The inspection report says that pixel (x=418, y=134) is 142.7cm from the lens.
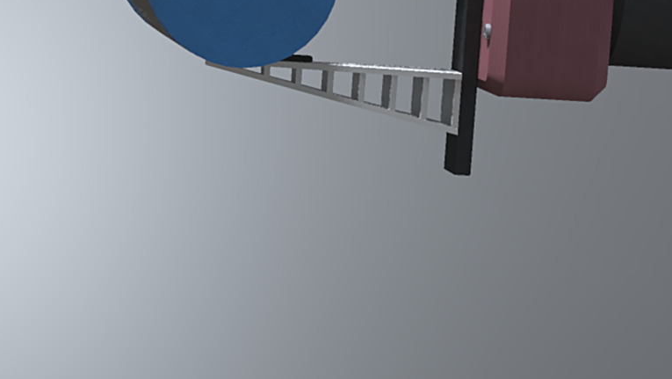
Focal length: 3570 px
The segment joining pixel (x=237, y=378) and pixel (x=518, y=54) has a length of 25.4cm.
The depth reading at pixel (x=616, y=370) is 137.3cm.
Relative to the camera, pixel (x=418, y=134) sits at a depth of 142.7cm.
